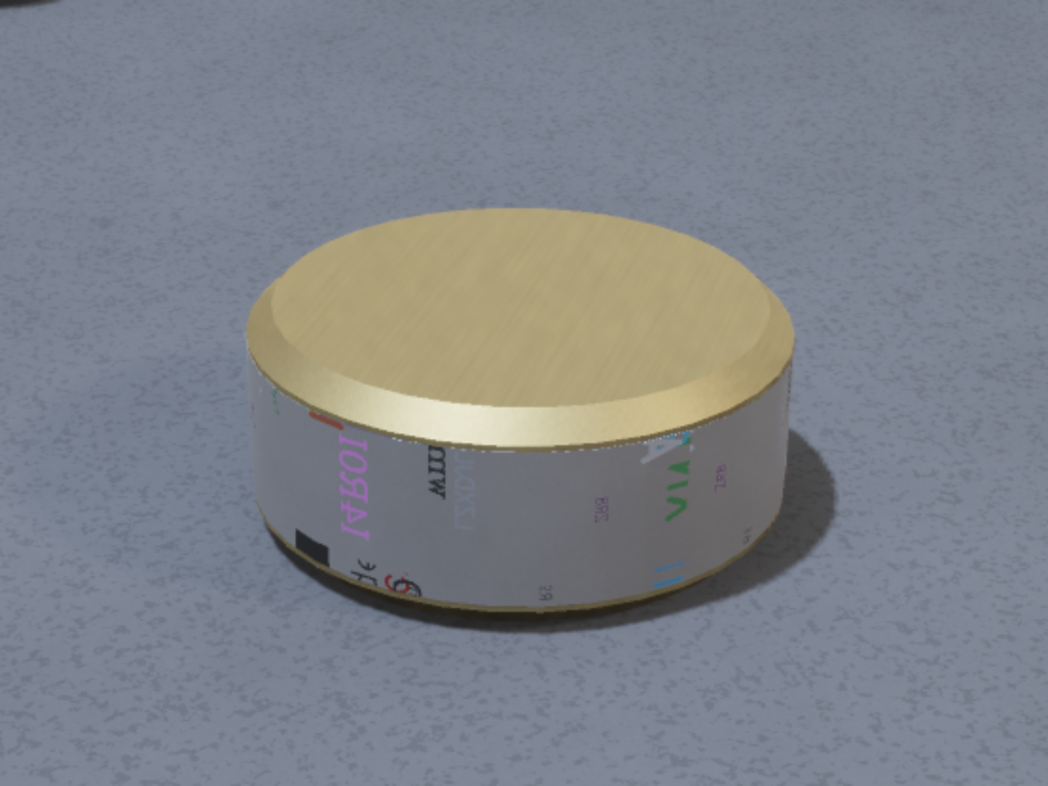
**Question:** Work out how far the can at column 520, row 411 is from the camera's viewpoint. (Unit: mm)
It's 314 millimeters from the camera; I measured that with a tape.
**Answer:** 314

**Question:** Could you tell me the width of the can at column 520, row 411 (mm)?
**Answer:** 81

